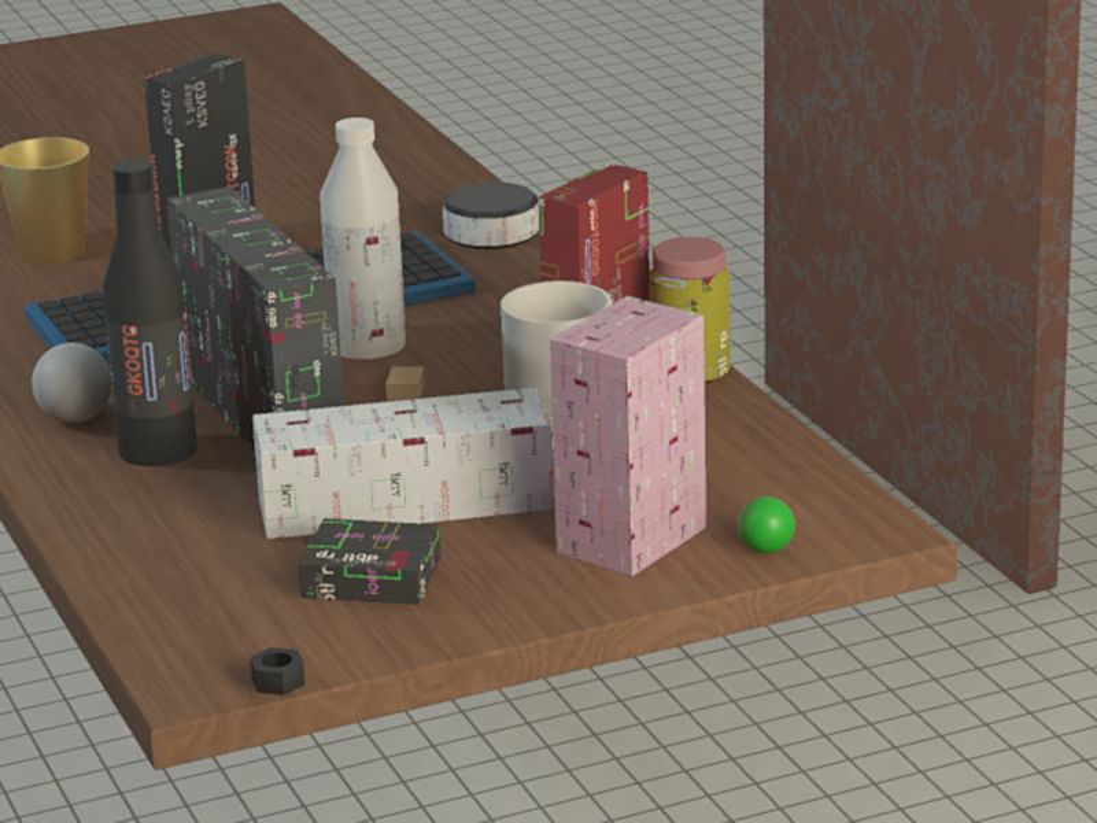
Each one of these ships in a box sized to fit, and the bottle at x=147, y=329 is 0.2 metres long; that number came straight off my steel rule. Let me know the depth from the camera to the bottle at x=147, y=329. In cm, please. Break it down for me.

True size ≈ 20.0 cm, as given
Edges: (131, 159), (158, 466)
Size in the image = √((158 − 131)² + (466 − 159)²) = 308 px
Focal length ≈ 3130 px
Distance from the camera = focal length × true size ÷ size in the image = 3130 × 20.0 ÷ 308 = 203.2 cm
